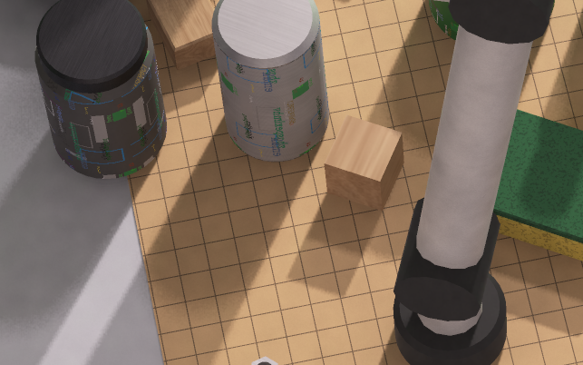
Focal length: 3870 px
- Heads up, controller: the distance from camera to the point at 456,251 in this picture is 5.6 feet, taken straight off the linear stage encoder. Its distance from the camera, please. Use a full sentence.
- The point at 456,251 has a depth from the camera of 5.6 feet.
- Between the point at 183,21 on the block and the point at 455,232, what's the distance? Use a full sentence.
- Between the point at 183,21 on the block and the point at 455,232, the distance is 0.8 feet.
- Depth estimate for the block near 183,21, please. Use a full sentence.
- The block near 183,21 sits 6.2 feet from the camera.
